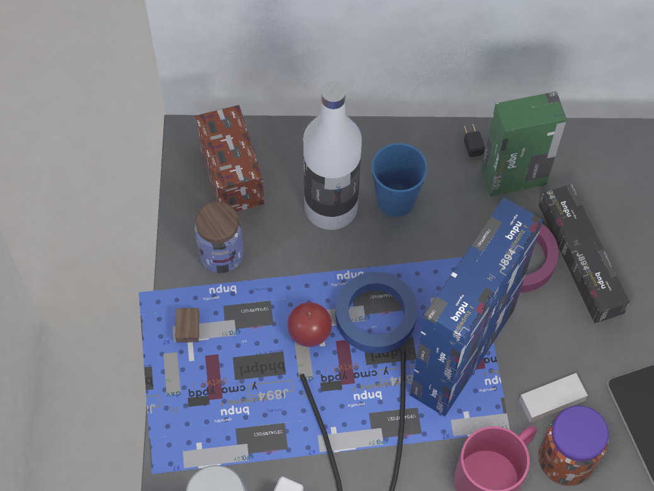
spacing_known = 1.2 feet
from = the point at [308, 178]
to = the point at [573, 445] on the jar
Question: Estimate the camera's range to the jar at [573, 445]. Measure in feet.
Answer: 4.2 feet

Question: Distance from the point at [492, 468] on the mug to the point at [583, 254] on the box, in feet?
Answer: 0.8 feet

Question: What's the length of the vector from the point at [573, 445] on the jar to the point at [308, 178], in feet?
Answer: 1.2 feet

